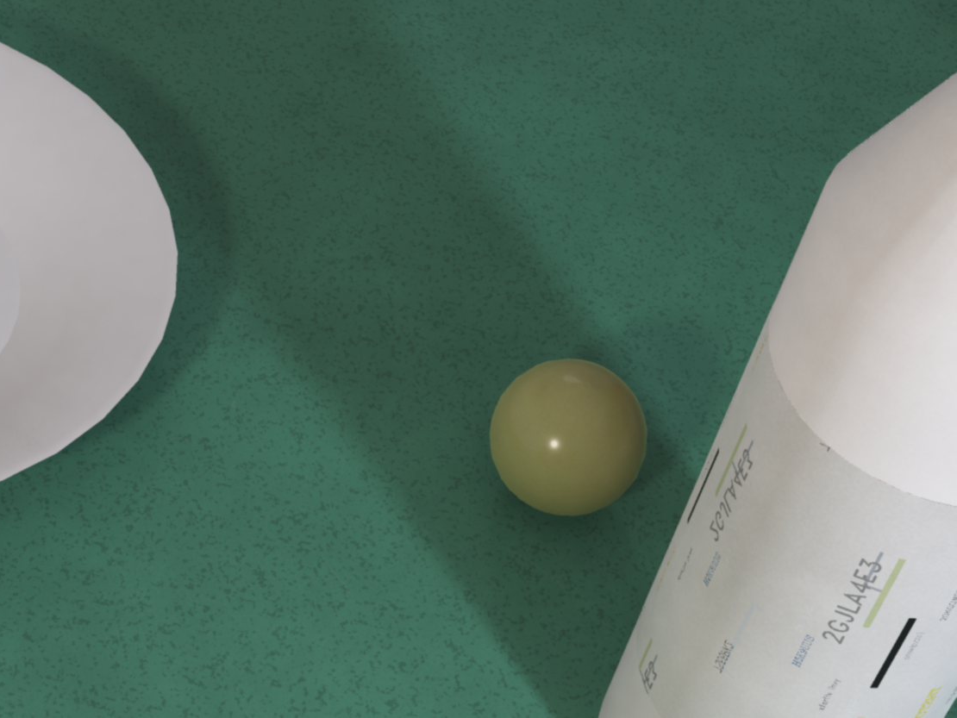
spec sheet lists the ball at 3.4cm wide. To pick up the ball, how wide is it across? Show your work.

Physical span: about 3.4 cm (your figure)
No estimate is needed, so the answer is 3.4 cm.
